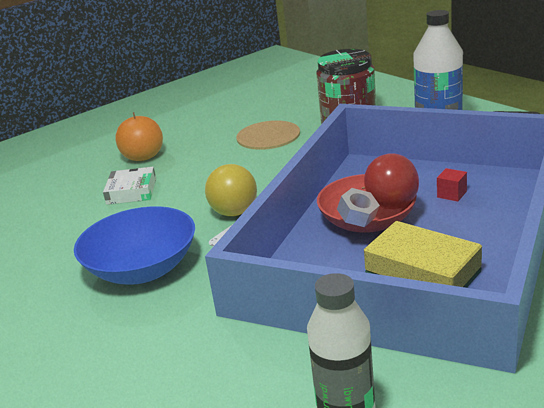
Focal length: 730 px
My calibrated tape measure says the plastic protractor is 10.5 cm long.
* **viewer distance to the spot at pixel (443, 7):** 410.3 cm
